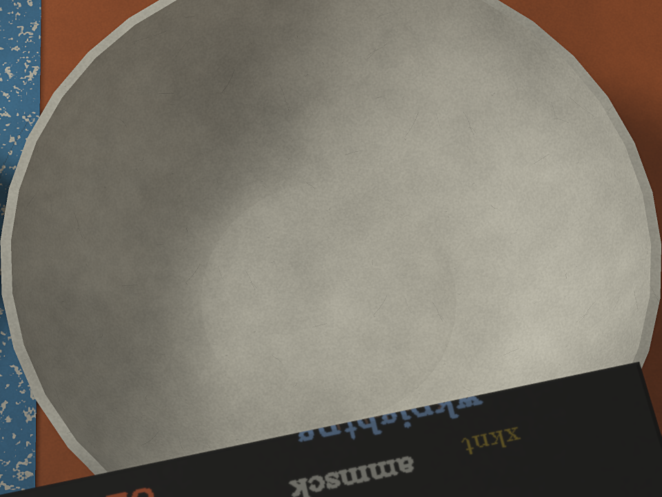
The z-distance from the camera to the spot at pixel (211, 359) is 583 millimeters.
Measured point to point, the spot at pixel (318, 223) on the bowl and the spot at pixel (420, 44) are 64 millimeters apart.
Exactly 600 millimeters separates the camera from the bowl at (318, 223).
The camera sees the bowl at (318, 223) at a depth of 600 millimeters.
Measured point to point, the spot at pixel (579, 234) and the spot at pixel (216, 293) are 113 millimeters apart.
